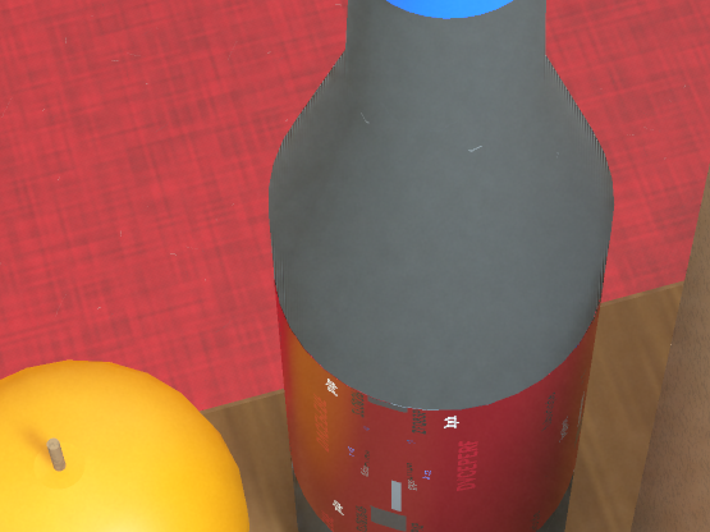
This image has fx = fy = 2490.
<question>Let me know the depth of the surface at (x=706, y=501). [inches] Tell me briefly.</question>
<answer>It's about 17.6 inches away.</answer>
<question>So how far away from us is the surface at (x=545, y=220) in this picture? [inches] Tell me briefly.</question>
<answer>That's 16 inches.</answer>
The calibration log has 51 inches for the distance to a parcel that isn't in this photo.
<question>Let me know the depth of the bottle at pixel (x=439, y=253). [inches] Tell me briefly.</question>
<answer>15.9 inches or so.</answer>
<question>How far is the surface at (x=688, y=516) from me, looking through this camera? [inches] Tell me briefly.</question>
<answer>It's about 18.4 inches away.</answer>
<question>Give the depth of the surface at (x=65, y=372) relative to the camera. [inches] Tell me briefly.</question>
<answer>It's roughly 19.9 inches from the lens.</answer>
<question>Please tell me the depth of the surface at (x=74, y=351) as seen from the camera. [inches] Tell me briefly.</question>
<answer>The surface at (x=74, y=351) sits about 60.6 inches away.</answer>
